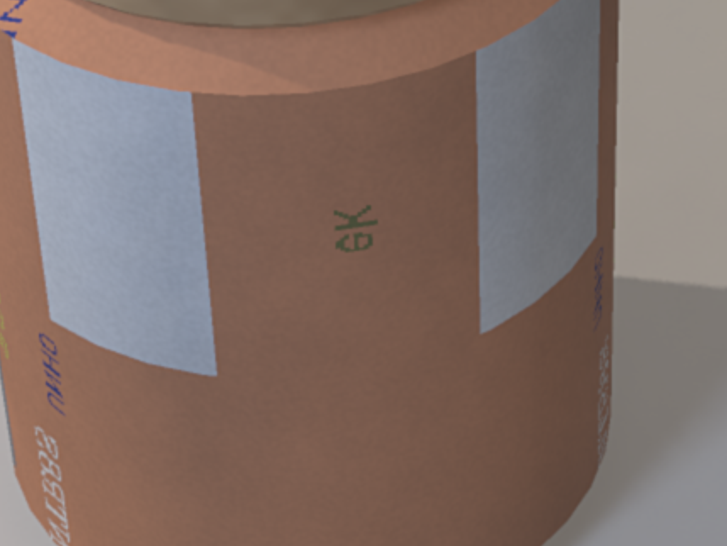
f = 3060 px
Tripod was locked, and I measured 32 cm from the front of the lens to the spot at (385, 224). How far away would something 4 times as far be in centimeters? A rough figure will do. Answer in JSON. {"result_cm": 128}
